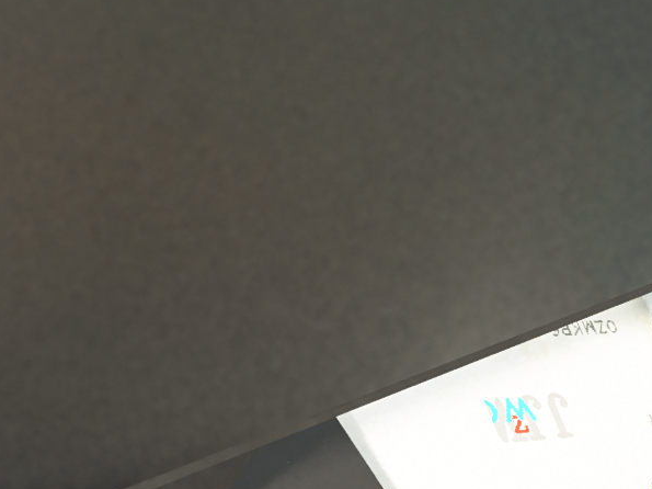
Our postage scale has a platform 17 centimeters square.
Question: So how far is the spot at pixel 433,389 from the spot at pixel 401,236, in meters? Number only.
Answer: 0.271

